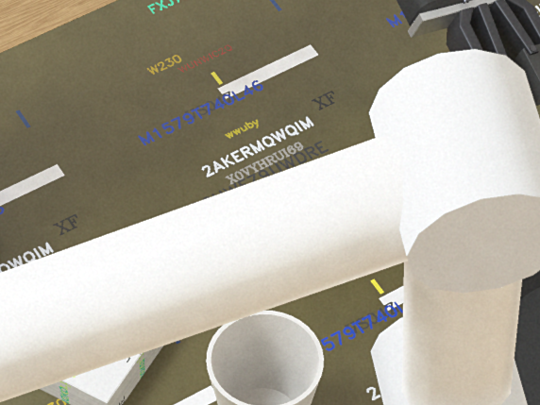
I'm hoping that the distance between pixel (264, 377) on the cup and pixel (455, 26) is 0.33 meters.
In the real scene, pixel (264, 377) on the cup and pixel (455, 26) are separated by 0.27 meters, point to point.
